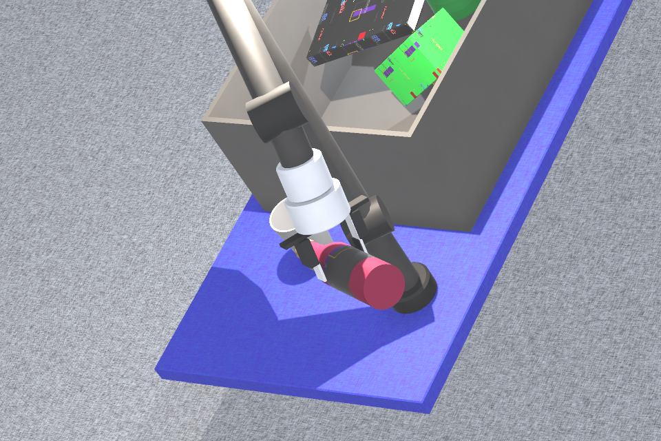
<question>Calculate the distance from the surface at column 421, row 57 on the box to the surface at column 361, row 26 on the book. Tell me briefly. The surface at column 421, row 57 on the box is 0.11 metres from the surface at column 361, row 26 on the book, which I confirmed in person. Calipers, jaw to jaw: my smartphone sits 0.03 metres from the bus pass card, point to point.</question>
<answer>That's given as 0.11 metres.</answer>
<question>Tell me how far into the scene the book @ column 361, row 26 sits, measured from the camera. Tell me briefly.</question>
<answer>3.05 metres from the camera.</answer>
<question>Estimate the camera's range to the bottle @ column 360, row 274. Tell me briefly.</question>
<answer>That's 2.51 metres.</answer>
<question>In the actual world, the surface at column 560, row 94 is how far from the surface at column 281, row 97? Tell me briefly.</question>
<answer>Straight line: 0.62 metres.</answer>
